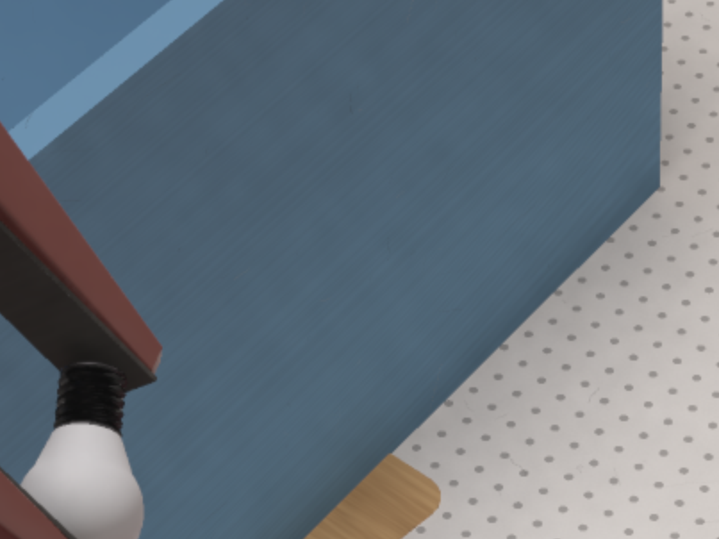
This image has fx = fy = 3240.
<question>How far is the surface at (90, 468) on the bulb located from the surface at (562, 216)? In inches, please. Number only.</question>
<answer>22</answer>
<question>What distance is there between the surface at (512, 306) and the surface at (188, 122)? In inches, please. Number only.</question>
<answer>9.1</answer>
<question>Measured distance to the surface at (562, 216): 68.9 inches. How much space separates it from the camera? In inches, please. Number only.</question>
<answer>68.9</answer>
